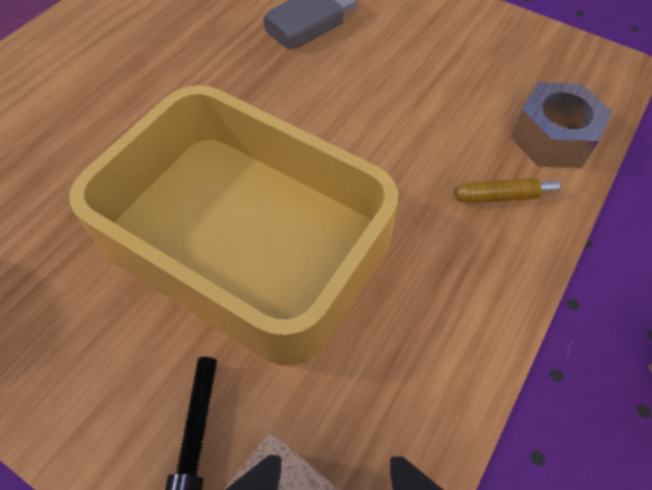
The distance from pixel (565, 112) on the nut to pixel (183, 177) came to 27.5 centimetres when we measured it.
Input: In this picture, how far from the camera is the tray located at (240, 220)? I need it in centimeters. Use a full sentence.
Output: The depth of the tray located at (240, 220) is 34.2 cm.
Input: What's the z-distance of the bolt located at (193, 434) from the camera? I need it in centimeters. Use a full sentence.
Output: In camera coordinates, the bolt located at (193, 434) has a depth of 26.8 cm.
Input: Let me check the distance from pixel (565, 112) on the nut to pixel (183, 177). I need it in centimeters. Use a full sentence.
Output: The direct distance between pixel (565, 112) on the nut and pixel (183, 177) works out to 27.5 cm.
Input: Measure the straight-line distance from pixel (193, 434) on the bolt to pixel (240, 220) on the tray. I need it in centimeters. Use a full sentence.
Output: From pixel (193, 434) on the bolt to pixel (240, 220) on the tray it is 13.3 cm.
